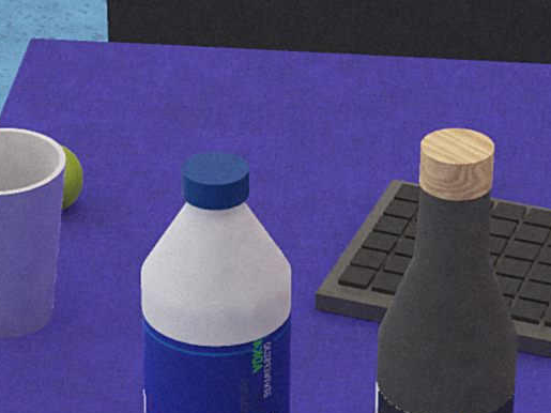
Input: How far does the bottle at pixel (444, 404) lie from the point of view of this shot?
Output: approx. 1064 millimeters
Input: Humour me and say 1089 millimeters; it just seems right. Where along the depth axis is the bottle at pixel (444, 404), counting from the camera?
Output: approx. 1064 millimeters
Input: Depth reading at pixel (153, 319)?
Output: approx. 1142 millimeters
